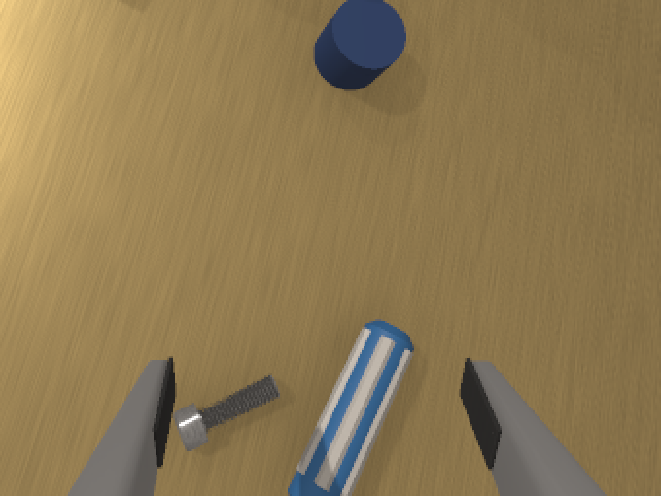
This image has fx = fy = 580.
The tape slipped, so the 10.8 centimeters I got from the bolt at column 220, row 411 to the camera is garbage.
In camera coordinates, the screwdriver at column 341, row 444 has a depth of 19.1 centimeters.
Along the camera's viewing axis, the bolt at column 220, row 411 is 18.9 centimeters out.
